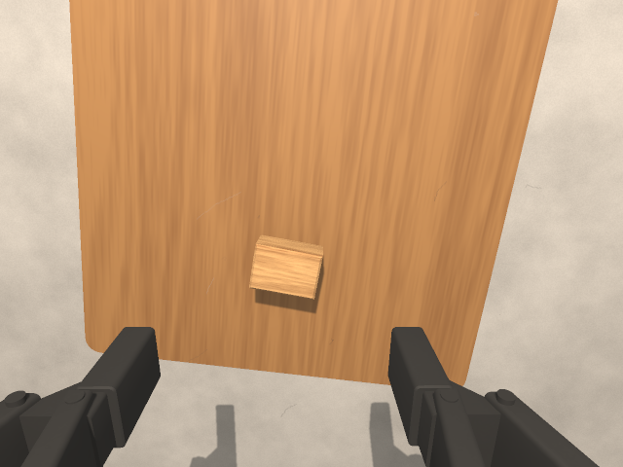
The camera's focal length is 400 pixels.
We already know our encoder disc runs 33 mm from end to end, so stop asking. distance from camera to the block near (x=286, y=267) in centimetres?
24.3
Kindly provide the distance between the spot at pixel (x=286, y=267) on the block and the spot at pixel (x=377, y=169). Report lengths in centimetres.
8.3
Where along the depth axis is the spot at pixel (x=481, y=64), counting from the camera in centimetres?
23.2
